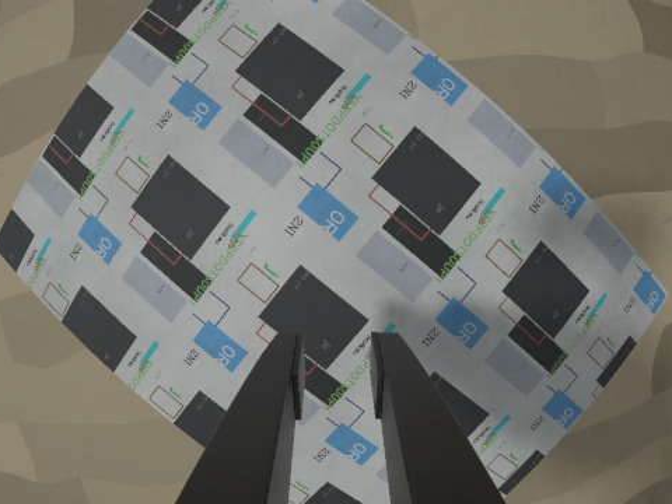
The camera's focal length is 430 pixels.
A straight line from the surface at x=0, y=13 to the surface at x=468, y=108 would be 265 mm long.
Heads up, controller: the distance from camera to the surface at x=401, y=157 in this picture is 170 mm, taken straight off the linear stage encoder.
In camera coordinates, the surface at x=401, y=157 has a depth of 170 mm.
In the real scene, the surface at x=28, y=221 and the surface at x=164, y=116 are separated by 89 mm, point to point.
